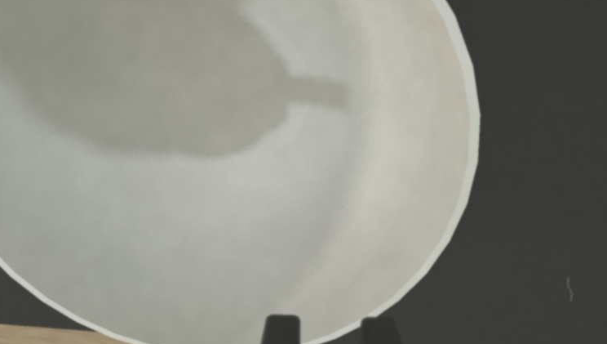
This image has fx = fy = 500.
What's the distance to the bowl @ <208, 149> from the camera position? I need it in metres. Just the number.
0.243
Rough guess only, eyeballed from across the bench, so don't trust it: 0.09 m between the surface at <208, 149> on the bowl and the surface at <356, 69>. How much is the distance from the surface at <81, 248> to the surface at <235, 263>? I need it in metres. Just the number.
0.069
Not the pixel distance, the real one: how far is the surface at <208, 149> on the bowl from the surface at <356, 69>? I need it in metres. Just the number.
0.082
